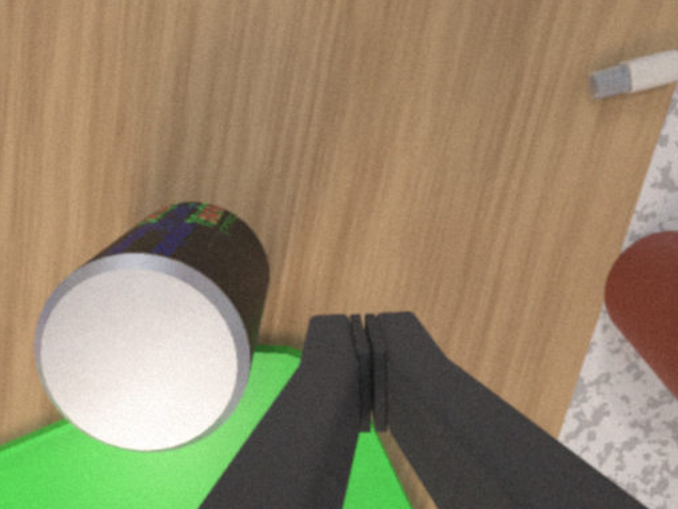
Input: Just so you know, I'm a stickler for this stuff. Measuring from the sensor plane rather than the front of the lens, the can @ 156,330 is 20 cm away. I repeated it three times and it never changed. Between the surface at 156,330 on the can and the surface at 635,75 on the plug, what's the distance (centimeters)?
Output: 23.2
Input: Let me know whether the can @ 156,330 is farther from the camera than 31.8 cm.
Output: No
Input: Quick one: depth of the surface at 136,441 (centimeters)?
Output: 21
